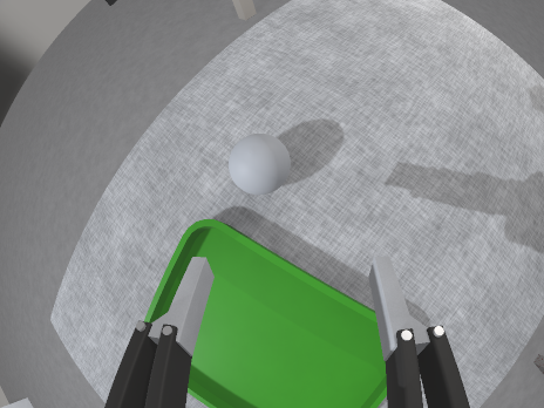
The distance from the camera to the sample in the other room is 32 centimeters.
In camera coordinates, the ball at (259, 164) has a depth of 20 centimeters.
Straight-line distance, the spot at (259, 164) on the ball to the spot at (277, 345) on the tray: 16.9 centimeters.
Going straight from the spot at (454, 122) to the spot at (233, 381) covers 38.3 centimeters.
